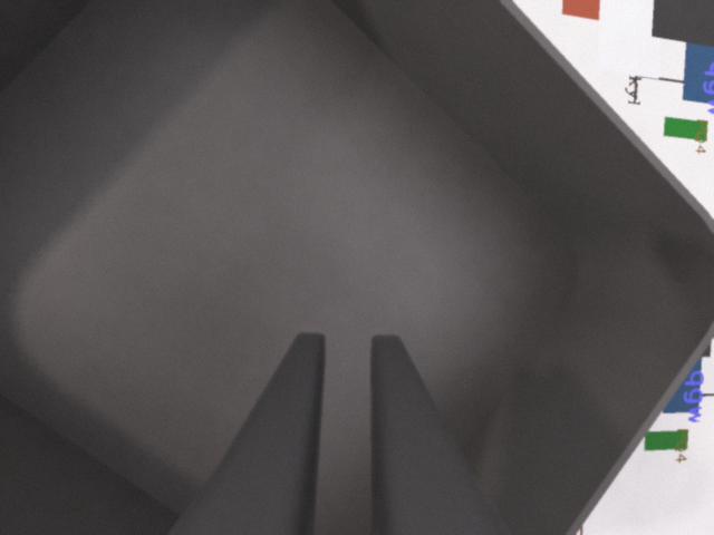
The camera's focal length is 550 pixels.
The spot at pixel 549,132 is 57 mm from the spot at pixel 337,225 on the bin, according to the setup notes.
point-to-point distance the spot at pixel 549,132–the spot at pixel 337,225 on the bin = 57 mm
